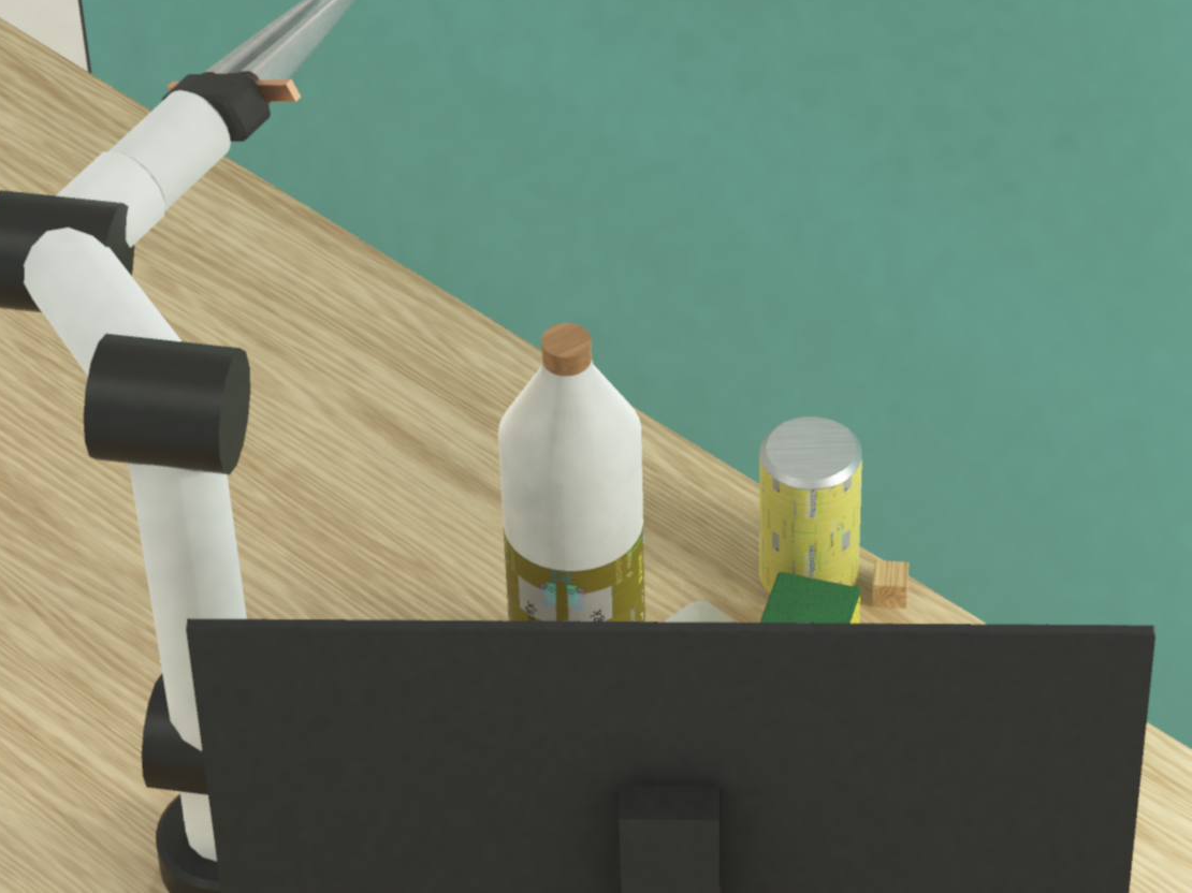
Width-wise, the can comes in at 0.2 feet.
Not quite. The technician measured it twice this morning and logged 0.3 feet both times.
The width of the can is 0.3 feet.
